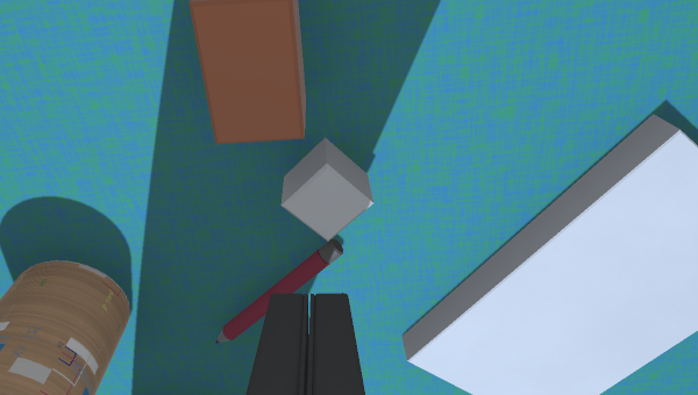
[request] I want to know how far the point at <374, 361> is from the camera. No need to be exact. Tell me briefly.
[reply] I'd estimate 12 inches.
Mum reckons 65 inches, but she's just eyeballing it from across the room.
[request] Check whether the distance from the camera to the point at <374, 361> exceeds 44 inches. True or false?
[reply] false
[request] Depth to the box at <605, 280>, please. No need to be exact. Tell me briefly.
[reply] About 10 inches.
